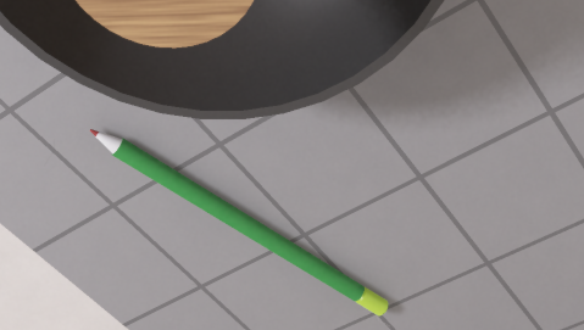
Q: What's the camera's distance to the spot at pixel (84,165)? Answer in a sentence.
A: The z-distance from the camera to the spot at pixel (84,165) is 31.6cm.
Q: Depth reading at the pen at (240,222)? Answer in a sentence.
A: The camera is separated from the pen at (240,222) by 32cm.
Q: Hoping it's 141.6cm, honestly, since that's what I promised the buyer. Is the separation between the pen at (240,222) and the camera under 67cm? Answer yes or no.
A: yes
